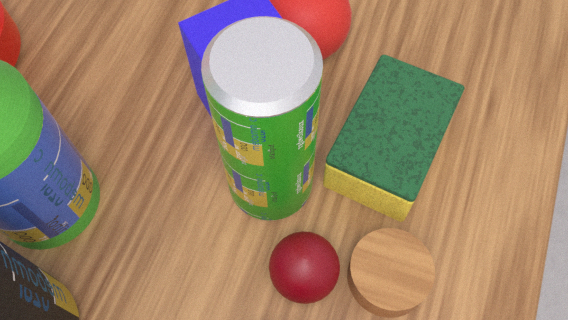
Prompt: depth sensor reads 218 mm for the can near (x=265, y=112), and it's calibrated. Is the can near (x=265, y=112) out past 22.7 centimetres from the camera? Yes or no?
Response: No

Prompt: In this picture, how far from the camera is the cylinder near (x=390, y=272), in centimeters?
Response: 29.6 centimetres

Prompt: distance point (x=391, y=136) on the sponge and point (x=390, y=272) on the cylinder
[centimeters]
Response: 7.3 centimetres

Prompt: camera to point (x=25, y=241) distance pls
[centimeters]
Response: 30.8 centimetres

